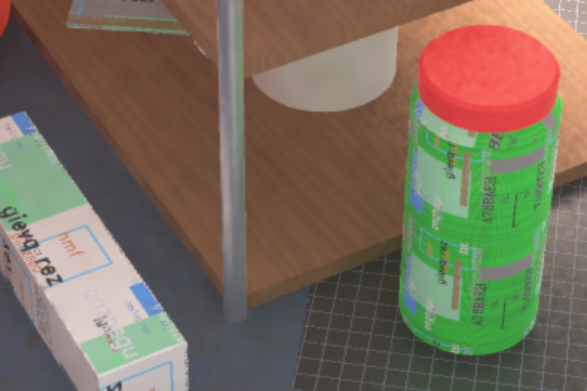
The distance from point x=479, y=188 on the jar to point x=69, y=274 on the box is 0.2m.
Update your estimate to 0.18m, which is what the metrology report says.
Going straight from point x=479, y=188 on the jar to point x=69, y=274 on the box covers 0.18m.
